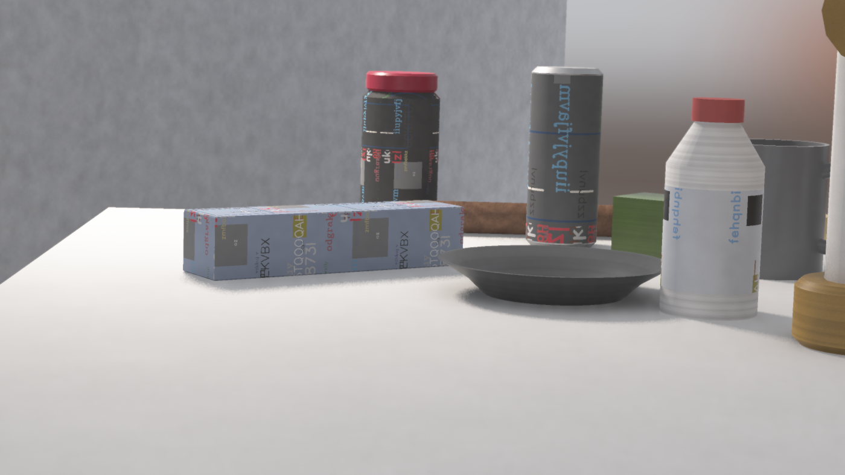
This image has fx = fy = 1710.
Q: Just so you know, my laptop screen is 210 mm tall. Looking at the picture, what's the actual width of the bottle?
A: Around 56 mm
